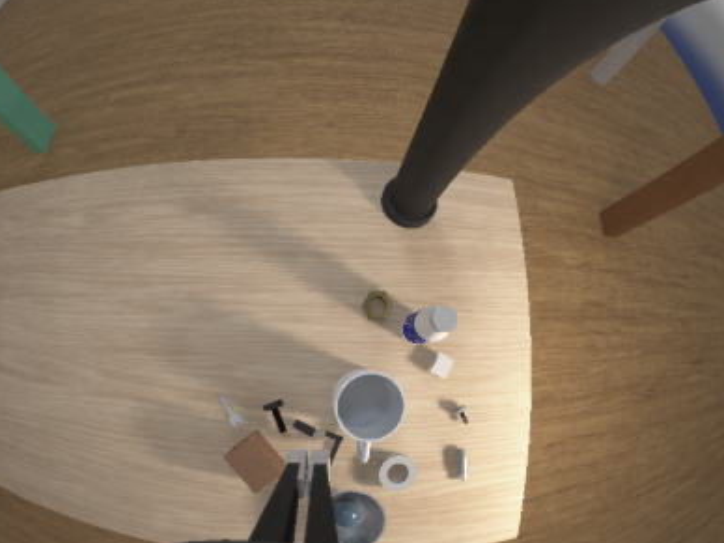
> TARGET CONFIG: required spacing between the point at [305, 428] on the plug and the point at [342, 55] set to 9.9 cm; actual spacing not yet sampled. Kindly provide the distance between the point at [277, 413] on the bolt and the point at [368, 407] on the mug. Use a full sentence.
Taking depth into account, the point at [277, 413] on the bolt and the point at [368, 407] on the mug are 12.9 cm apart.
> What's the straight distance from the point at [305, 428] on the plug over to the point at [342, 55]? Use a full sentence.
The direct distance between the point at [305, 428] on the plug and the point at [342, 55] works out to 175 cm.
